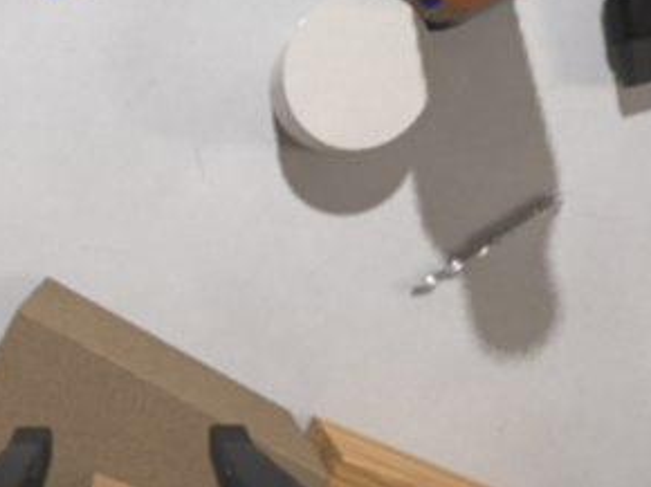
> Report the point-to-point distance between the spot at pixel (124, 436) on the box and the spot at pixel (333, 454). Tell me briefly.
Straight line: 8.9 centimetres.
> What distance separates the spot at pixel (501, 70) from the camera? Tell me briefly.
About 29.3 centimetres from the camera.
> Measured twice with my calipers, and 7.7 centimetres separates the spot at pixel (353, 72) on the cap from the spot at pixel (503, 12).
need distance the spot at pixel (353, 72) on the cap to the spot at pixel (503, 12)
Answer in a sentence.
I get 7.7 centimetres.
